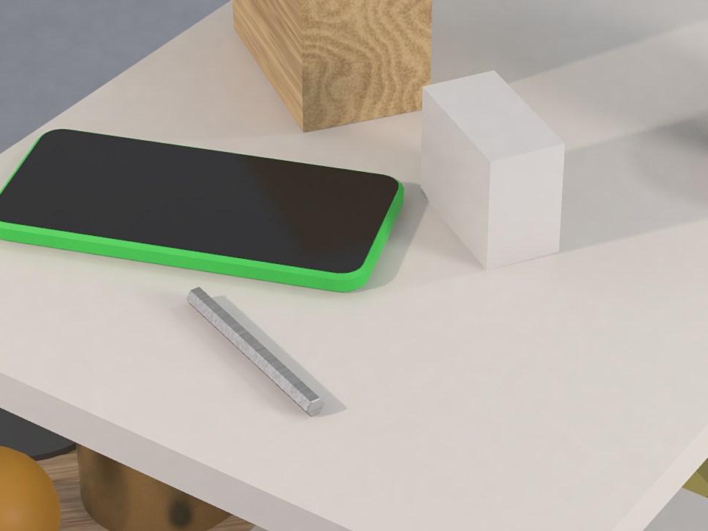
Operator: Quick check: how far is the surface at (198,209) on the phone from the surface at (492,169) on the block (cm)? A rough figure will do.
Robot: 12 cm.
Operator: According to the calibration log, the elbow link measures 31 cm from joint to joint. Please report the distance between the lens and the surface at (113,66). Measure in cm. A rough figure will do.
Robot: 296 cm.
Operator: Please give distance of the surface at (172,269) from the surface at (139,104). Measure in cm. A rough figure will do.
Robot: 12 cm.
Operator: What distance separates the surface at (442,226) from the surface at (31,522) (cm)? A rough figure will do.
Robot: 37 cm.
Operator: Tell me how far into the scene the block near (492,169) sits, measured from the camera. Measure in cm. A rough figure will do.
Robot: 87 cm.
